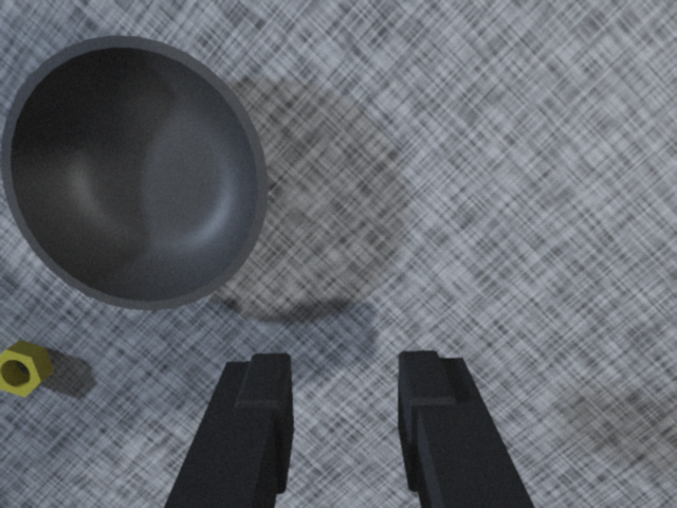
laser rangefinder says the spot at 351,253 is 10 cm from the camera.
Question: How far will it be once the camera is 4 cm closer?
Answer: 6 cm

